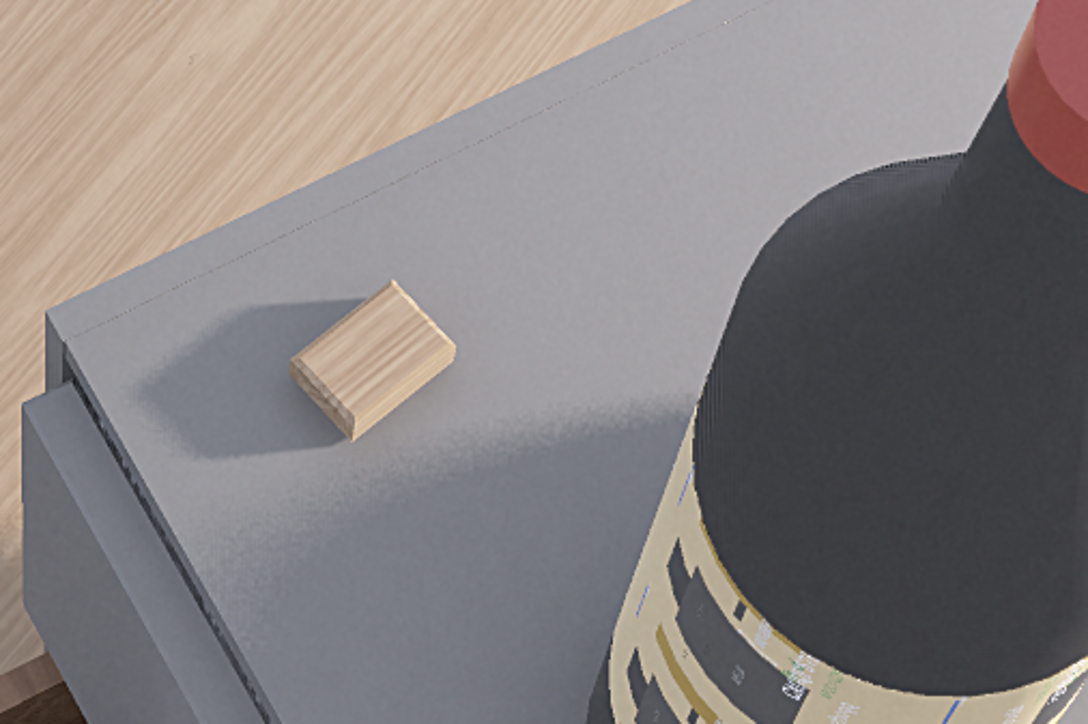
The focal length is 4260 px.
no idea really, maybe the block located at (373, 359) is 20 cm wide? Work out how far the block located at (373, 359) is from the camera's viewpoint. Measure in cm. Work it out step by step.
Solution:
True size ~ 2.0 cm
Endpoints: (341, 321), (403, 398)
Apparent size = sqrt((403 - 341)**2 + (398 - 321)**2) = 99 px
Depth = focal length * true size / apparent size = 4260 * 2.0 / 99 = 86.1 cm
